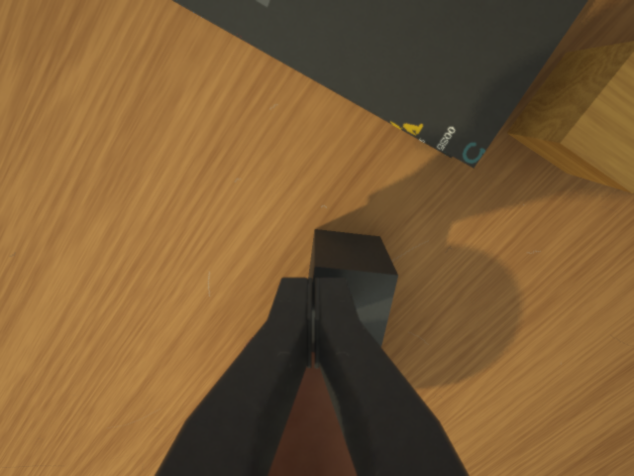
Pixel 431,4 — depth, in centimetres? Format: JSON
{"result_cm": 10.5}
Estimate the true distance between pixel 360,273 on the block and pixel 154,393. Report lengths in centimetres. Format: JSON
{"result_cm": 14.4}
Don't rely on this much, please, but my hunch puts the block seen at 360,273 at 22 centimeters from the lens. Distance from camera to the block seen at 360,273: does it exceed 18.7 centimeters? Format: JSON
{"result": false}
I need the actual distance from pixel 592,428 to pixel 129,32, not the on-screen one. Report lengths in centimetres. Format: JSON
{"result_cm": 30.4}
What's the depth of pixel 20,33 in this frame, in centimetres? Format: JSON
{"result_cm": 12.7}
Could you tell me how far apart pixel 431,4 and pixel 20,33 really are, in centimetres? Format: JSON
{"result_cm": 14.3}
